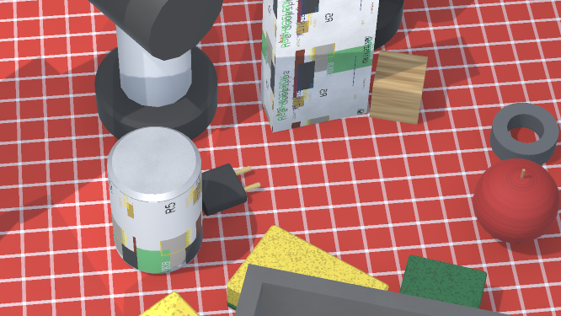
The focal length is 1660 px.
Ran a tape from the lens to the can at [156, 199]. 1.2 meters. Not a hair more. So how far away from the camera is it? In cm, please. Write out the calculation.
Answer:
Distance = 120.0 cm (your figure)
There's nothing to calculate: the depth is 120.0 cm.
